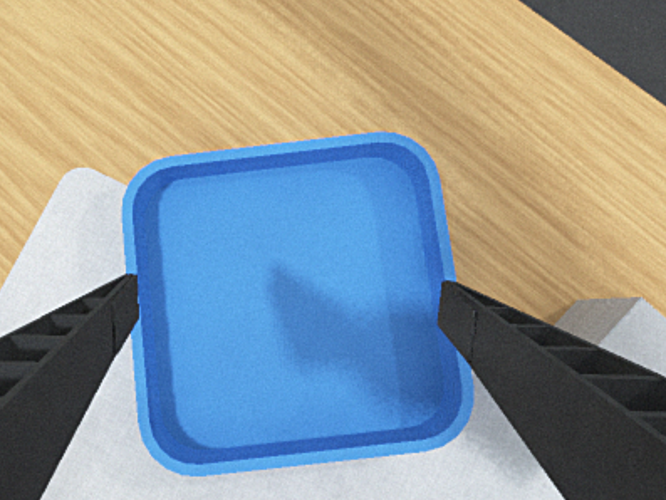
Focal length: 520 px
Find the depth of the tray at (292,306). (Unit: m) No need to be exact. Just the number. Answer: 0.31
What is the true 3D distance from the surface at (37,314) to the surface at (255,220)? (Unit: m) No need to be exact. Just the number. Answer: 0.14
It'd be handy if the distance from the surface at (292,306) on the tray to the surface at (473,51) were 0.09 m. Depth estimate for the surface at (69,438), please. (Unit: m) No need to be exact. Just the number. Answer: 0.11
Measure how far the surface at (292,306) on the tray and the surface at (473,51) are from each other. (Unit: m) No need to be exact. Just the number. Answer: 0.2
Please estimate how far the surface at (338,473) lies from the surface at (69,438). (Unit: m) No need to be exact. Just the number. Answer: 0.22
